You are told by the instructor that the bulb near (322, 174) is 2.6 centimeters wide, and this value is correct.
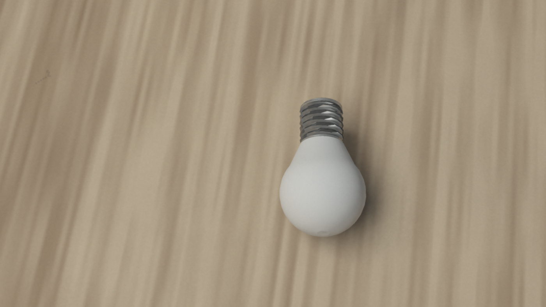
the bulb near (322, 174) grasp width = 2.6 centimeters
